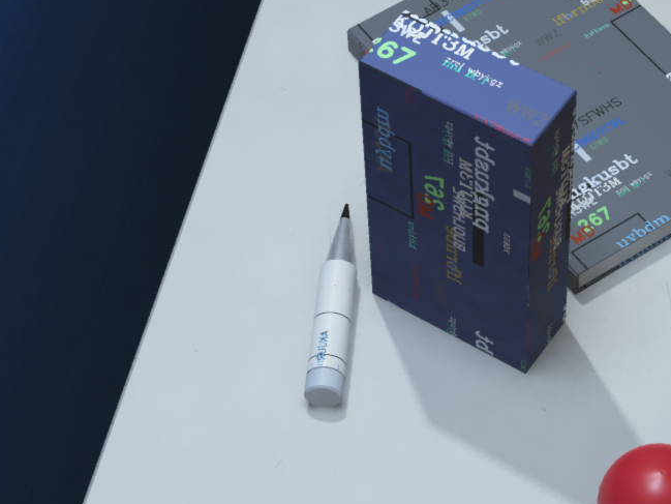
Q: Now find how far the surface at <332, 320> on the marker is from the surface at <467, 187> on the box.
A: Roughly 125 millimetres in a straight line.
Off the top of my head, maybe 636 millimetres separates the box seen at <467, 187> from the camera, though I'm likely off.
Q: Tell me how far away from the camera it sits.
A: Close to 1041 millimetres.
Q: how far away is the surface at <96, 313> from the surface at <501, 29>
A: Straight line: 378 millimetres.
